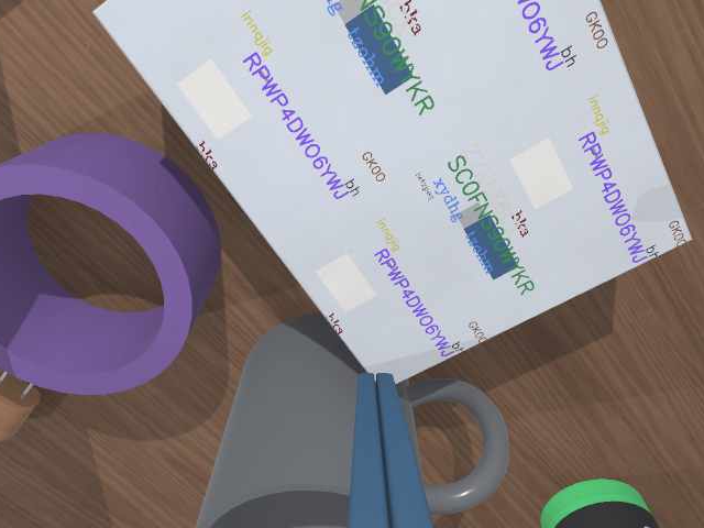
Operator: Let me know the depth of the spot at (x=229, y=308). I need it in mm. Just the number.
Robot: 254
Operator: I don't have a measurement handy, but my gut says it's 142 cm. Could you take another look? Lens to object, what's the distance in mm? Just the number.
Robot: 254
